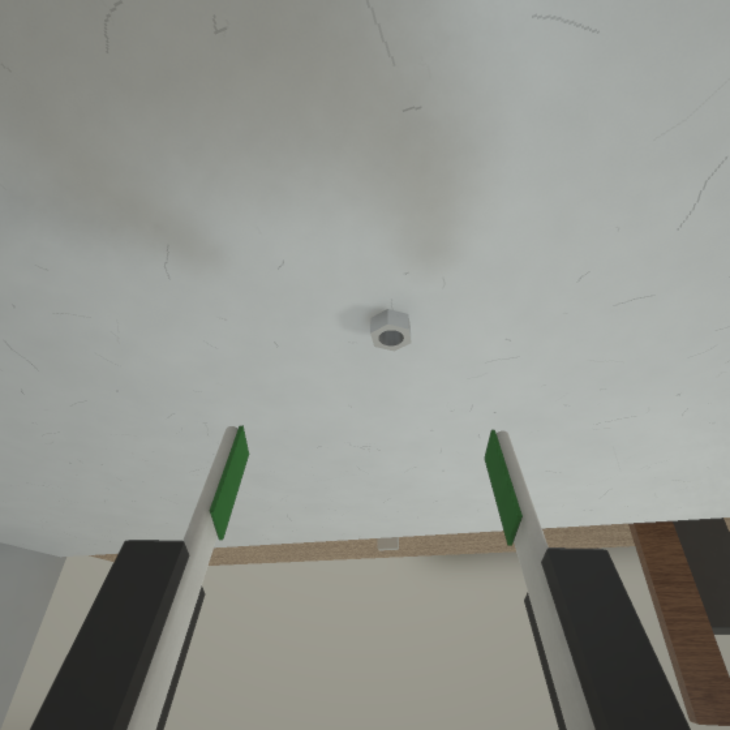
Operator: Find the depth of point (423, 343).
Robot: 0.24 metres.
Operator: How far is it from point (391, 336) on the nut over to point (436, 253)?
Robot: 0.055 metres.
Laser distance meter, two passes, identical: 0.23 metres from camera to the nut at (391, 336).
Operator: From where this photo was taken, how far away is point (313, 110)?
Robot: 0.142 metres.
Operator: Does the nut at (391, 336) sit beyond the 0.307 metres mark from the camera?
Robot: No.
